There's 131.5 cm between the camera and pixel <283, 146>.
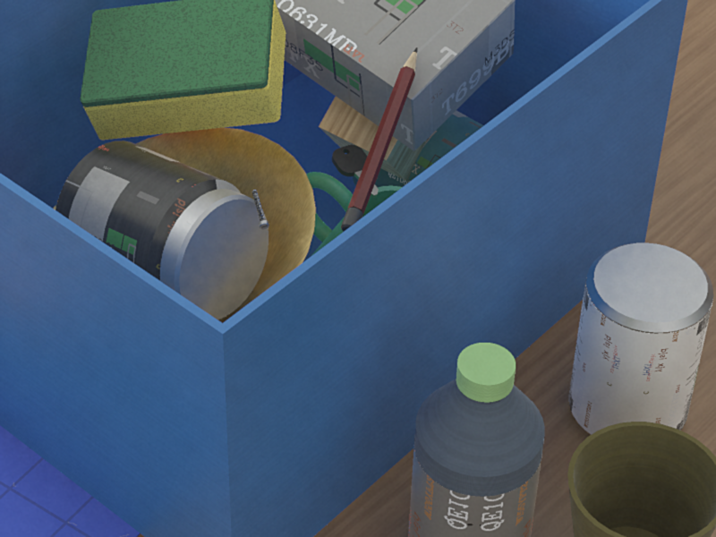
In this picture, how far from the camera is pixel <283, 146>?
131.5 cm.
